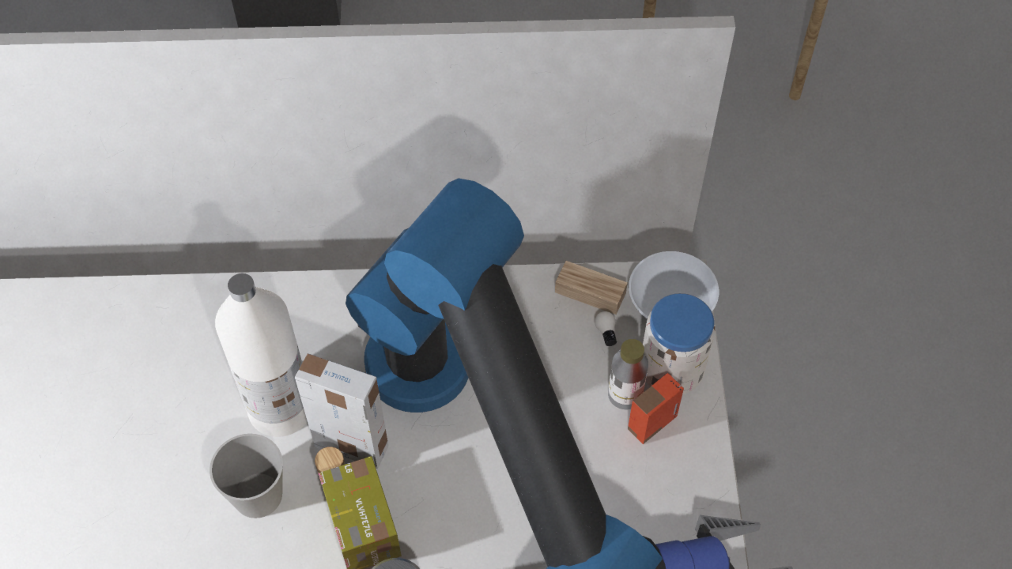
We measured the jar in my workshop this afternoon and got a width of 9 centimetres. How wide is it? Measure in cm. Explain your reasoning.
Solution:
Physical size = 9.0 cm (as stated)
Answer: 9.0 cm
